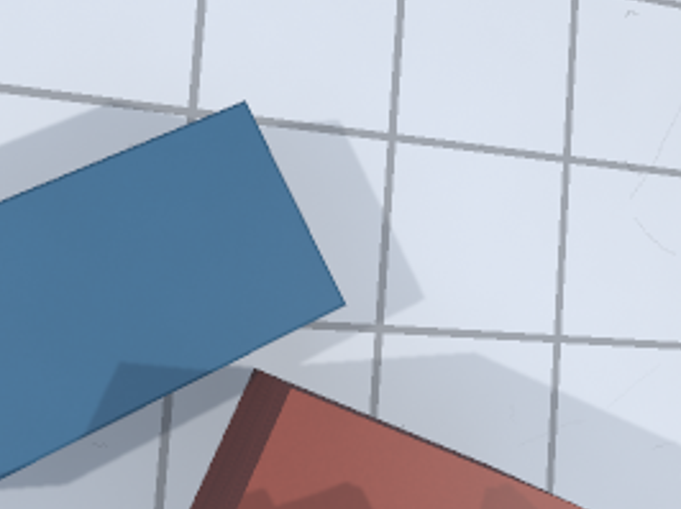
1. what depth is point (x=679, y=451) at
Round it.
Roughly 23 centimeters
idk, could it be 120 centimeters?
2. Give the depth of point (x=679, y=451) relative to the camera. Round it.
Roughly 23 centimeters
